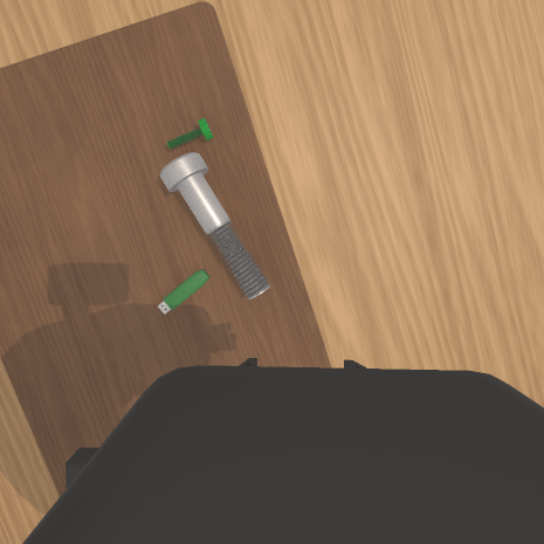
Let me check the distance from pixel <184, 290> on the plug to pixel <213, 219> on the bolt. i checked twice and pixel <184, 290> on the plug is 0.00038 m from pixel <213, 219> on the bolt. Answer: Roughly 0.06 m. The 0.00038 m figure must have the wrong number or unit.
